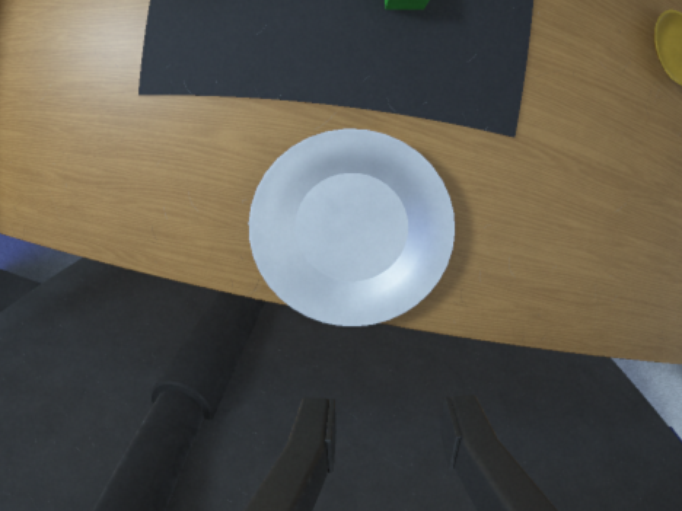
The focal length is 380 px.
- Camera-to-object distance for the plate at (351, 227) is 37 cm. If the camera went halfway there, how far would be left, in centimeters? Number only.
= 18.5
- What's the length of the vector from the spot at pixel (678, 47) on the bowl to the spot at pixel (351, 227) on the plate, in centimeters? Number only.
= 44.9
